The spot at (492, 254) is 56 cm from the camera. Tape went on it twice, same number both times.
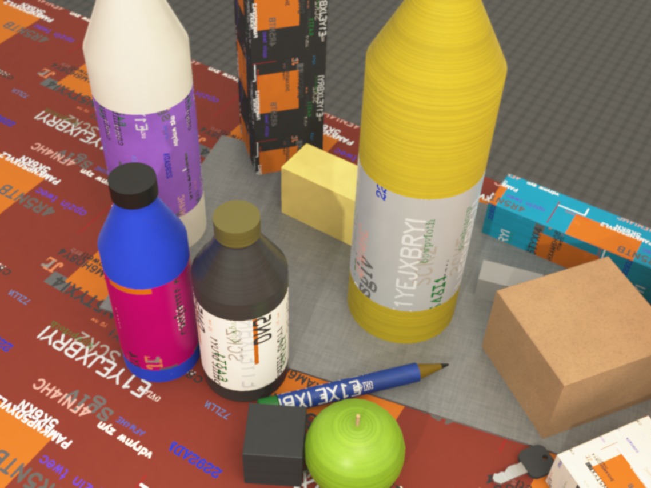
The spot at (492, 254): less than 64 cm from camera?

yes

